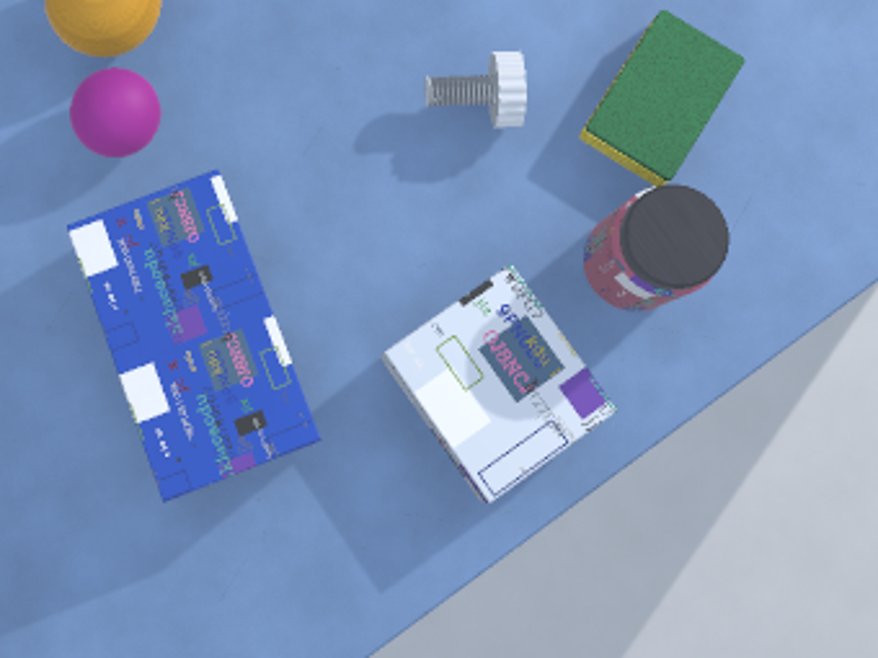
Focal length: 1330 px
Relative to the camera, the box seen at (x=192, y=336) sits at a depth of 30.2 inches.
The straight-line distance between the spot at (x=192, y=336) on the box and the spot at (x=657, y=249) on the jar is 10.5 inches.
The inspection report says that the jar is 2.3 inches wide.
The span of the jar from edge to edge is 2.3 inches.
